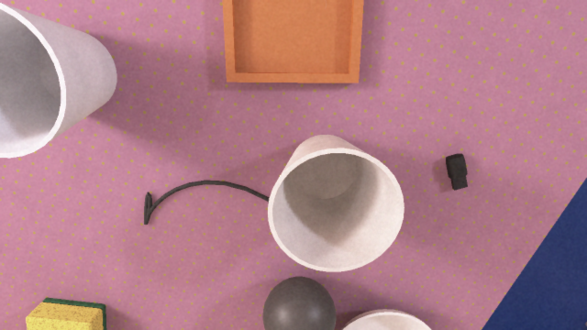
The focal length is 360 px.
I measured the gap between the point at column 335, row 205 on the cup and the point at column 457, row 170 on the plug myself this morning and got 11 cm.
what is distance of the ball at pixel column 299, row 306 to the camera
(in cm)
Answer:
30.2
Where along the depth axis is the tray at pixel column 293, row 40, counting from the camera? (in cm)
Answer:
28.5
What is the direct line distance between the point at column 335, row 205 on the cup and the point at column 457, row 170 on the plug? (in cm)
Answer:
11
